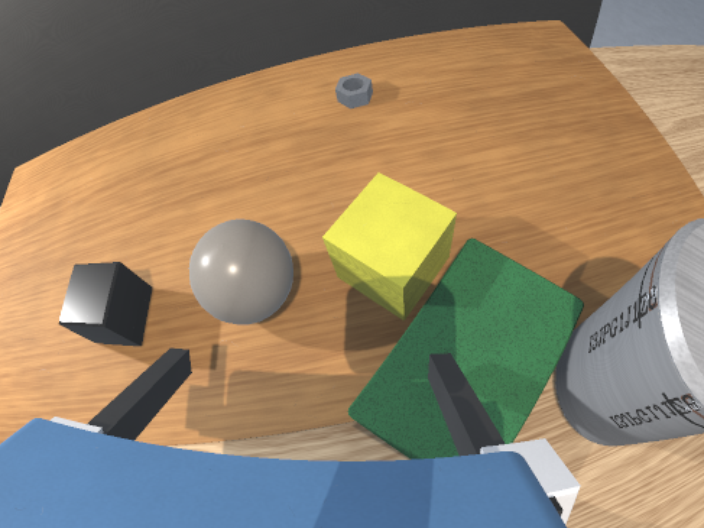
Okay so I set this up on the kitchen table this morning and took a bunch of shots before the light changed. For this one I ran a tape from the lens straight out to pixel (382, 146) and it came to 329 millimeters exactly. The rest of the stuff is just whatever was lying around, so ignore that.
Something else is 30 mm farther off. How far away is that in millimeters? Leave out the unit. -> 359
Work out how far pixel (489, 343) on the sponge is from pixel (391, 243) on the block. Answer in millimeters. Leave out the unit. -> 79
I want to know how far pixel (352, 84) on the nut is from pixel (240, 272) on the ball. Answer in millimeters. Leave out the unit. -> 233
